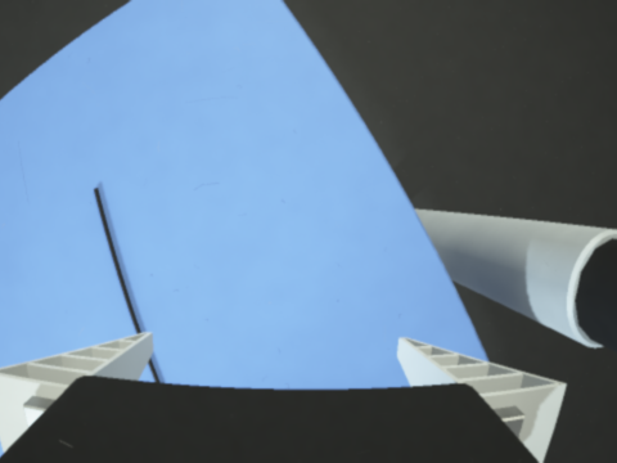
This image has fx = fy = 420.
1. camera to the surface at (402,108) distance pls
about 1169 millimeters
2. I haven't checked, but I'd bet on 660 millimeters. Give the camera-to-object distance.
about 1169 millimeters
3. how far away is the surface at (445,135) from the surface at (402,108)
about 150 millimeters
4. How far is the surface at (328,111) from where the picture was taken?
about 252 millimeters
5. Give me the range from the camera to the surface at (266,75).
about 247 millimeters
